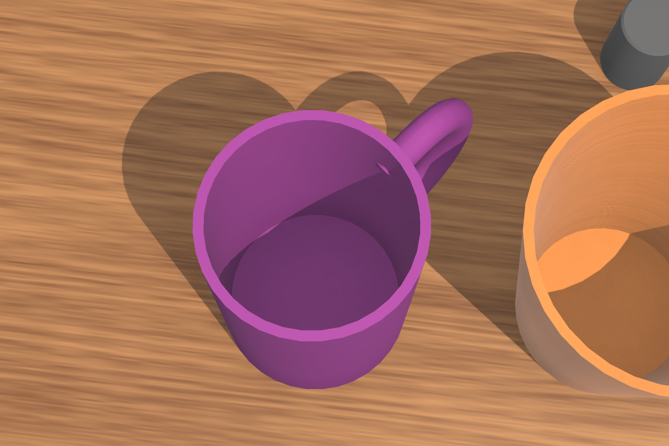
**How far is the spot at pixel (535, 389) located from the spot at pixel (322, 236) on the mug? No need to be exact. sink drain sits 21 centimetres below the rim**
Roughly 9 centimetres.

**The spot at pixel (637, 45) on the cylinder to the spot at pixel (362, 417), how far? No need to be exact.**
approx 16 centimetres

